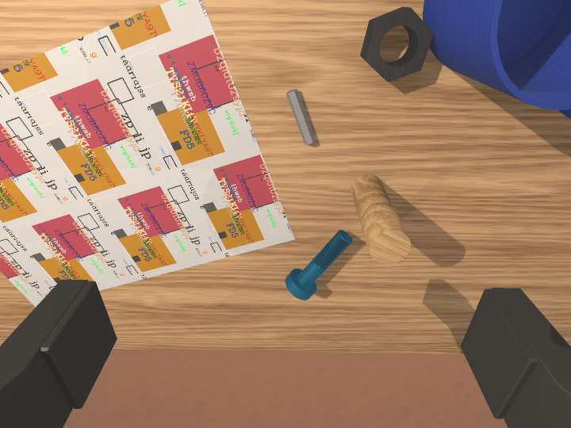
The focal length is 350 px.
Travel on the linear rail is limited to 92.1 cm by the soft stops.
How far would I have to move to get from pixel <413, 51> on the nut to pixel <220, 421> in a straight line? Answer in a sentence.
Taking depth into account, pixel <413, 51> on the nut and pixel <220, 421> are 211.6 cm apart.
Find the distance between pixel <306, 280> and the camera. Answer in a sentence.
Pixel <306, 280> is at a depth of 32.9 cm.
